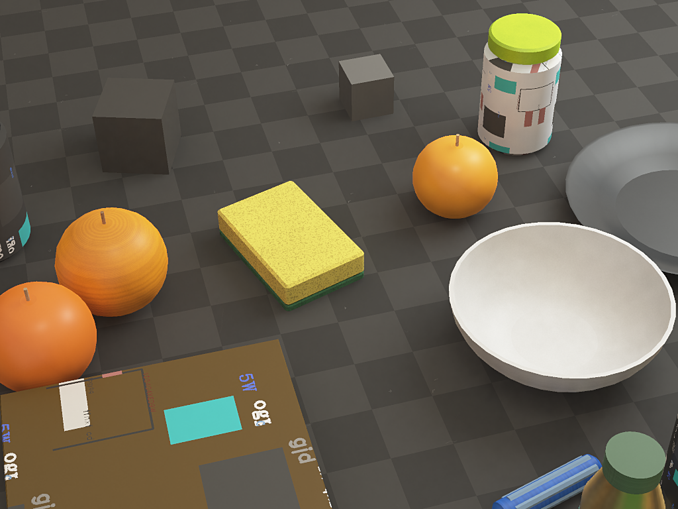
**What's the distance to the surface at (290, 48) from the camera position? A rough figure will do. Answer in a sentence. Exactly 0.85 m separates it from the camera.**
It's 0.85 m away.

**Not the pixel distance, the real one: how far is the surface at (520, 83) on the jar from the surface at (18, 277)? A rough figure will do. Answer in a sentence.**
I get 0.32 m.

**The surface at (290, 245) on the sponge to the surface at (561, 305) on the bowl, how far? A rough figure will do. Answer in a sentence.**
I get 0.15 m.

